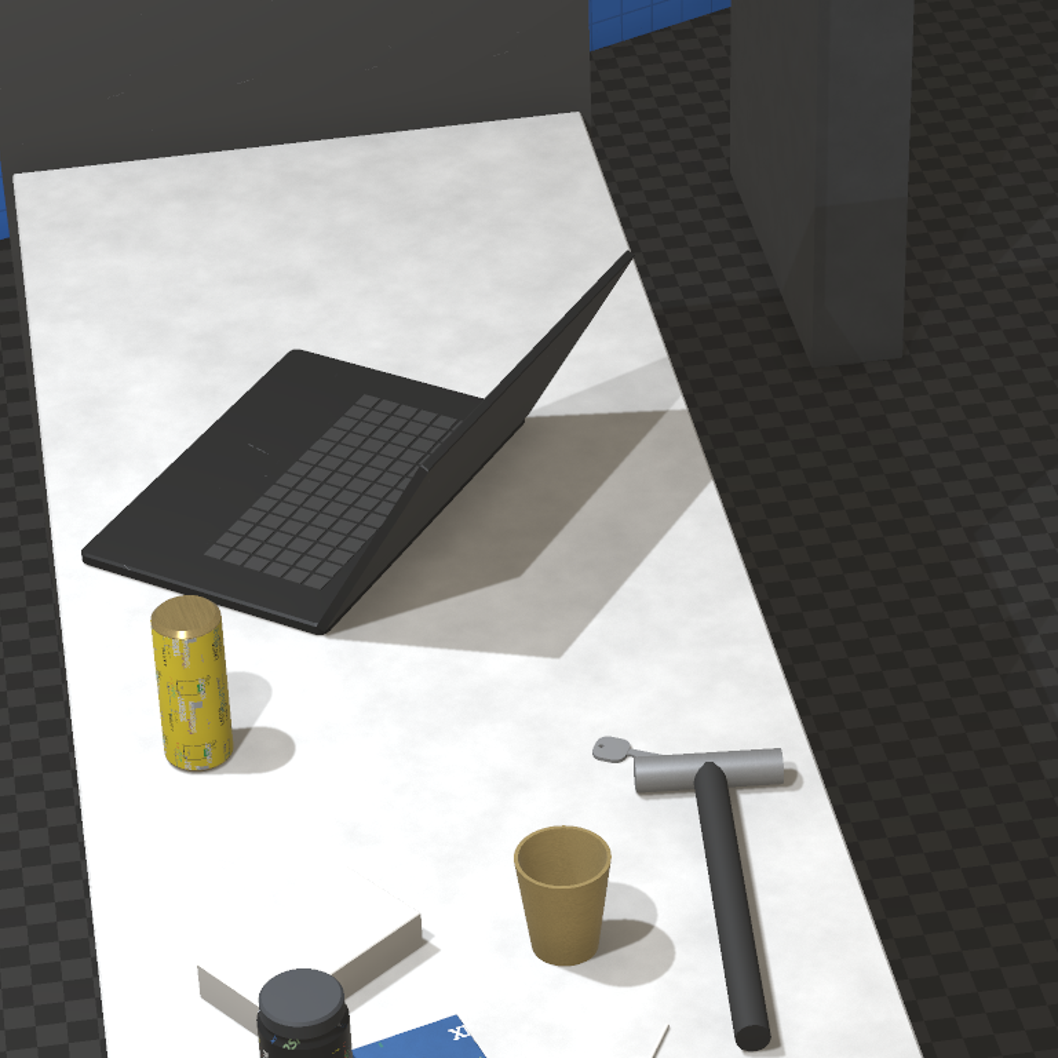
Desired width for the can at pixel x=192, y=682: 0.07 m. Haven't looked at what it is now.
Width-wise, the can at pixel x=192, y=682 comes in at 0.05 m.
